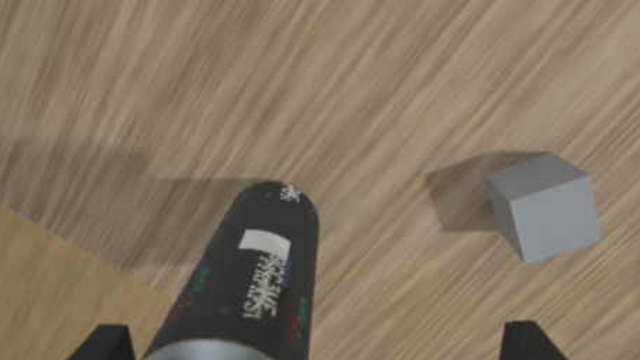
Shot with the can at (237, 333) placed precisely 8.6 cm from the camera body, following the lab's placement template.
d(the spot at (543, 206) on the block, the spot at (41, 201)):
19.8 cm.
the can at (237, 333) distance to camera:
8.6 cm.
